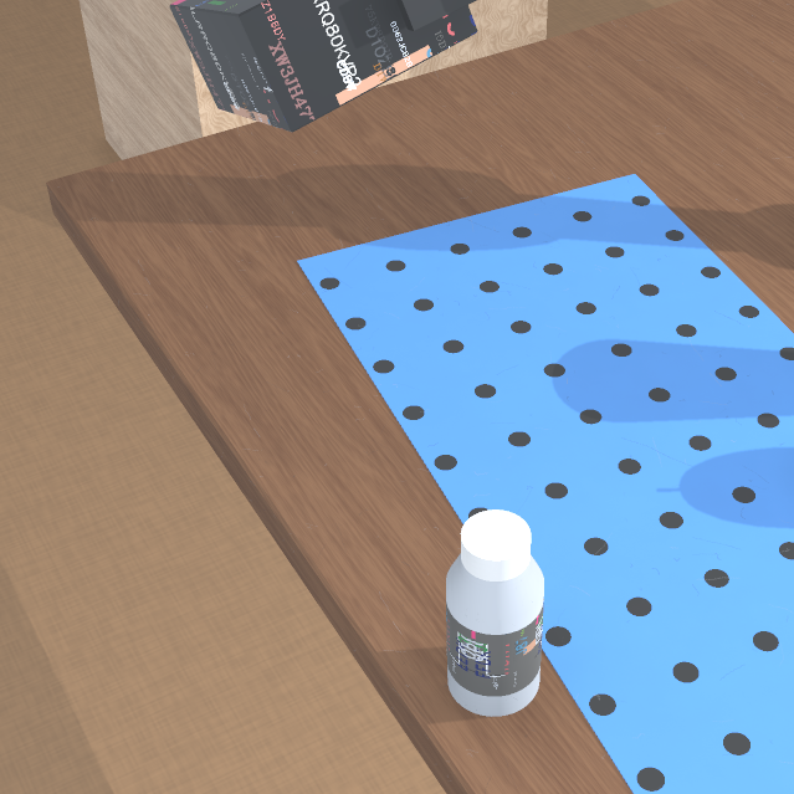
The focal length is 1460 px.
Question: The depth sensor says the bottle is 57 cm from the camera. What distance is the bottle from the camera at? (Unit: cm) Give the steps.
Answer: Depth ≈ 57.0 cm (given)
Answer: 57.0 cm
